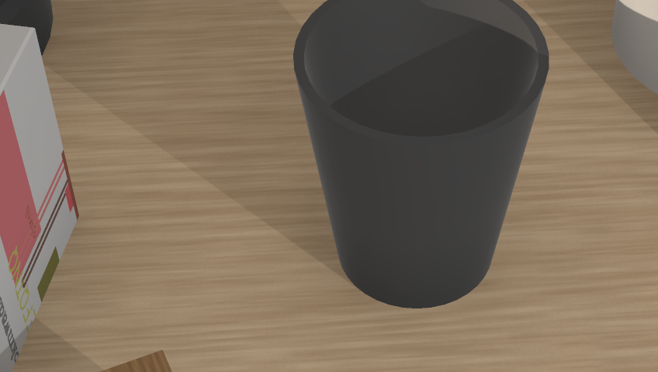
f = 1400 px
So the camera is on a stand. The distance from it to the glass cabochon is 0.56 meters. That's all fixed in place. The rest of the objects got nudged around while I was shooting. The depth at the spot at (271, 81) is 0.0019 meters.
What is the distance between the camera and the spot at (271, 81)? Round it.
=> About 0.51 meters, going by the photo. Is 0.0019 meters a typo?
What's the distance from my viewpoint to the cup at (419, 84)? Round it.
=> 0.43 meters
